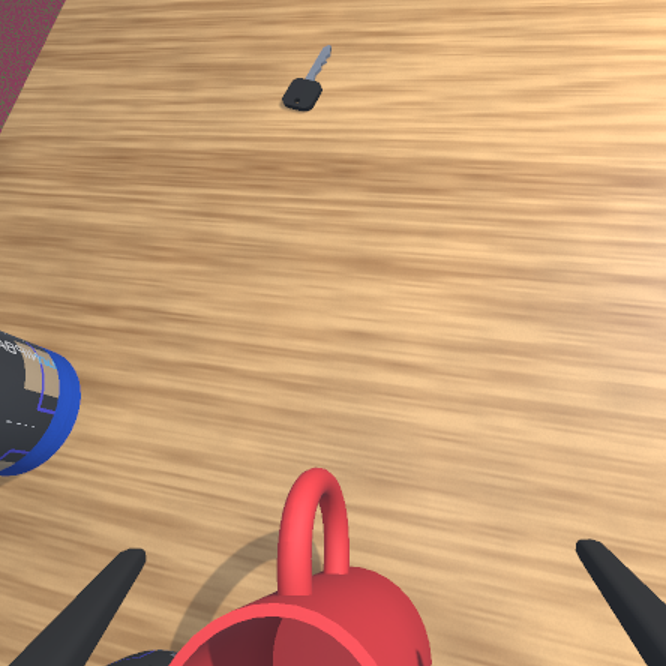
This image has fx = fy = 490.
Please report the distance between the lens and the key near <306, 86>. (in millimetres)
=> approximately 301 mm
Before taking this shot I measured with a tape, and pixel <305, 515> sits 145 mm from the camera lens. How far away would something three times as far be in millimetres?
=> 435 mm
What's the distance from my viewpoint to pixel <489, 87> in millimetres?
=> approximately 273 mm
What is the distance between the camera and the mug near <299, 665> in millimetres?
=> approximately 195 mm
